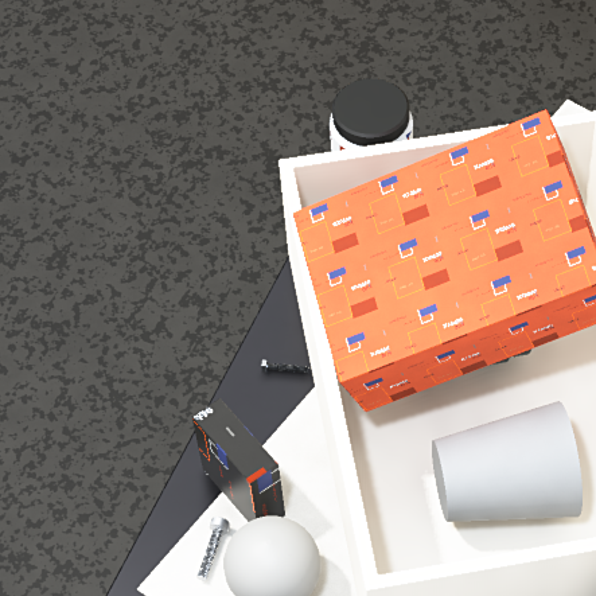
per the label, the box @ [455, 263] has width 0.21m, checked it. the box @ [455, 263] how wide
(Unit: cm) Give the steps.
True size ≈ 21.0 cm (given)
No estimate is needed, so the answer is 21.0 cm.
